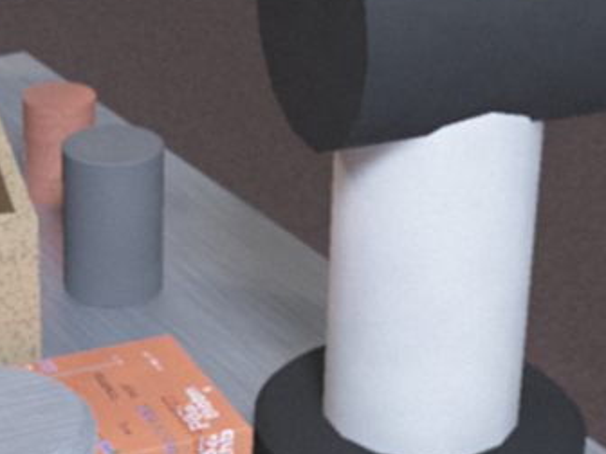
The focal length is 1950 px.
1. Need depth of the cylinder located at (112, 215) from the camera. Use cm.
85.4 centimetres
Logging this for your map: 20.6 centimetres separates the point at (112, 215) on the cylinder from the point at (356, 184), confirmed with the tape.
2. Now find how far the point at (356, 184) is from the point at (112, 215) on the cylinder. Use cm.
20.6 centimetres
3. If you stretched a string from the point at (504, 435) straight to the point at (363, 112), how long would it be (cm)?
15.7 centimetres
